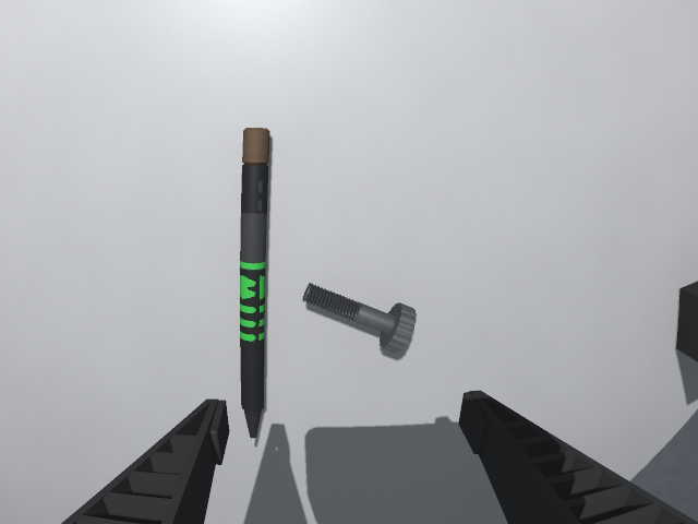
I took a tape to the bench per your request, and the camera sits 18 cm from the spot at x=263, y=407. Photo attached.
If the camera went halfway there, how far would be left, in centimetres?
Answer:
9 centimetres
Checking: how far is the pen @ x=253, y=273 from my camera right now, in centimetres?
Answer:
16.3 centimetres
